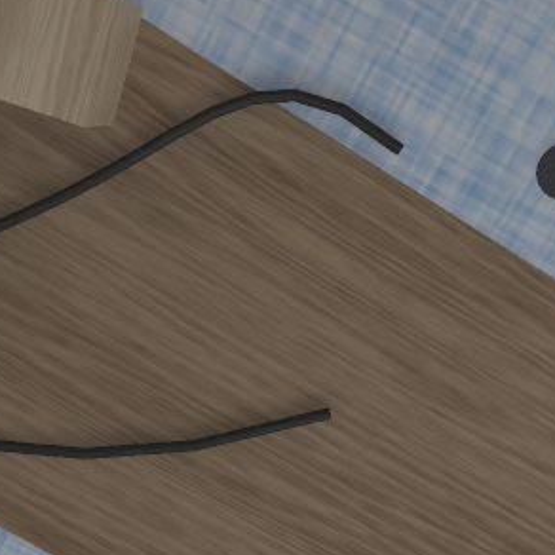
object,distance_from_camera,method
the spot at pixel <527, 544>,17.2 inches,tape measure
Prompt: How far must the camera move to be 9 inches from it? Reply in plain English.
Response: That would be 8.2 inches.

